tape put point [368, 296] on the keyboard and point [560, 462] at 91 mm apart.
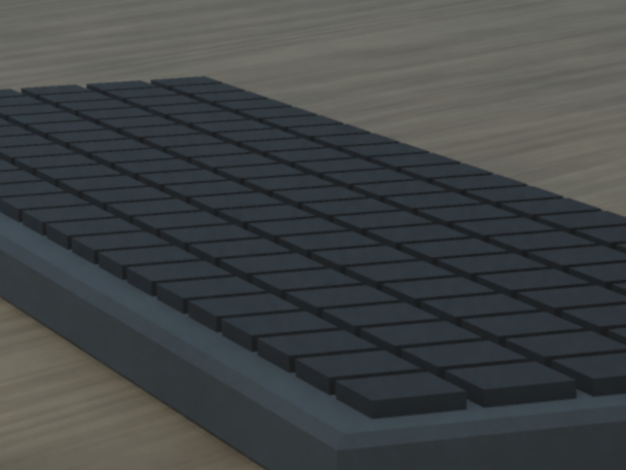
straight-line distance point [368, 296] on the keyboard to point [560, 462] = 91 mm
